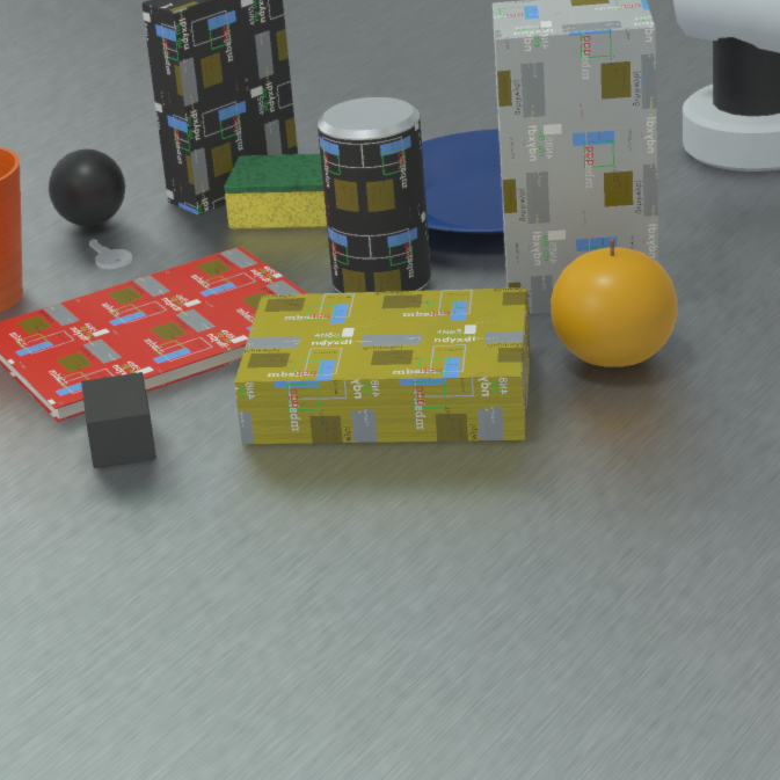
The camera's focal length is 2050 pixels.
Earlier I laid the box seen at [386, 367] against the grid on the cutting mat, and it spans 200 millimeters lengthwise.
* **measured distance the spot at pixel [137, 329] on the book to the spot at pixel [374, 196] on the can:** 211 millimeters
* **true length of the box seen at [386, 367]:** 200 millimeters
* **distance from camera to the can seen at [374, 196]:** 1567 millimeters
